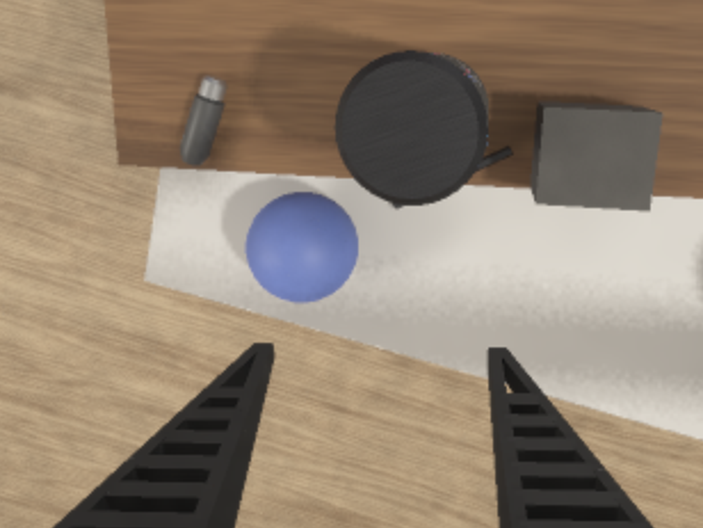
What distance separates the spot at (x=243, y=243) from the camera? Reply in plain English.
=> The distance between the lens and the spot at (x=243, y=243) is 42.5cm.
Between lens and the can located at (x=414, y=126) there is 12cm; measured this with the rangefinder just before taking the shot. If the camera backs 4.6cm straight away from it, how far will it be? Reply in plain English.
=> That would be 16.6cm.
